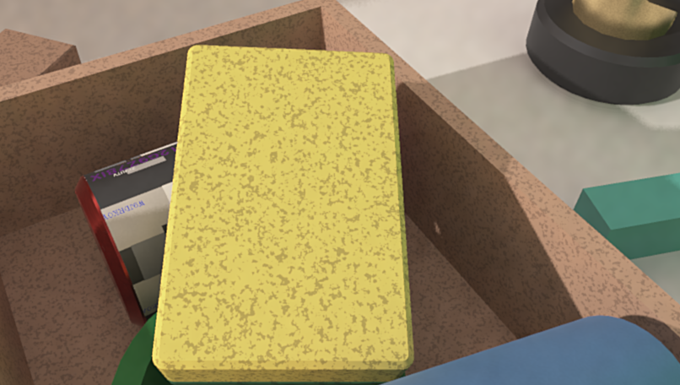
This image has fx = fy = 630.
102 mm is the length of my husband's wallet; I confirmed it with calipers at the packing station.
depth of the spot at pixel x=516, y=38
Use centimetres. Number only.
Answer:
43.2
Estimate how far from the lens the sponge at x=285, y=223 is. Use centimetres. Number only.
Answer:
19.3
